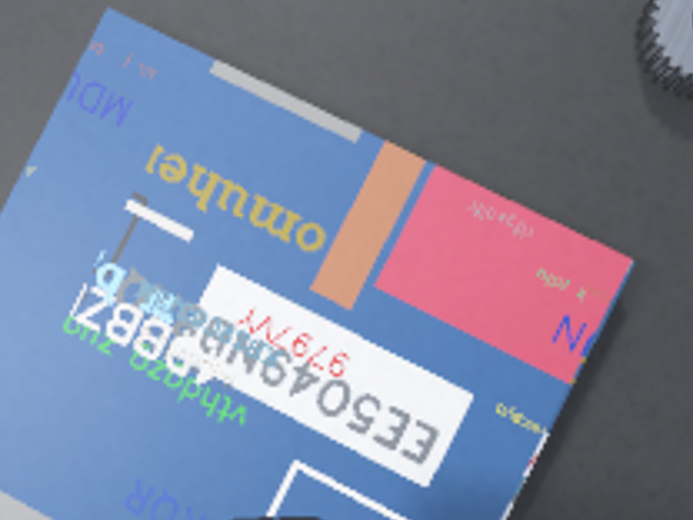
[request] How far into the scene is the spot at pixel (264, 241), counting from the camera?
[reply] It's 0.183 meters away.
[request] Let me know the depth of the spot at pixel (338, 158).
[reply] Estimated at 0.184 meters.
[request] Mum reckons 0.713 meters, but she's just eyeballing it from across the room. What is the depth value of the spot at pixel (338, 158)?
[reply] Around 0.184 meters.
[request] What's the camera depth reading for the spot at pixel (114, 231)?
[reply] 0.183 meters, roughly.
